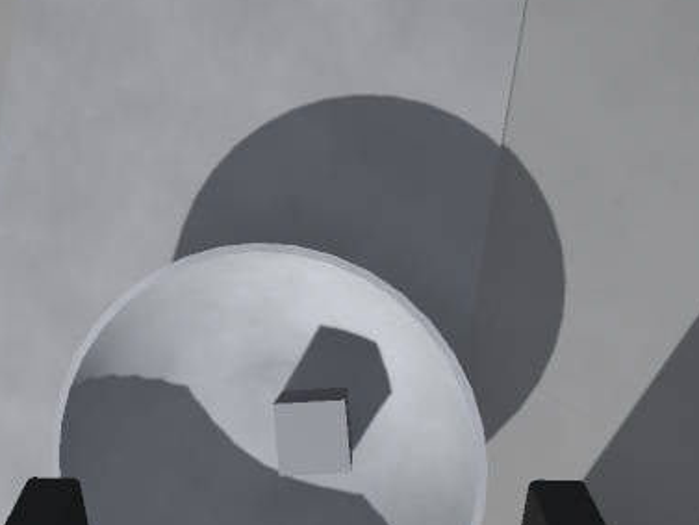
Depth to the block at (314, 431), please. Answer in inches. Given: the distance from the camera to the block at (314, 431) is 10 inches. 10 inches
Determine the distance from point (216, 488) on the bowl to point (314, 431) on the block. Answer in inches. 2.4 inches
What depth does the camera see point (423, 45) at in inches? 11.3 inches
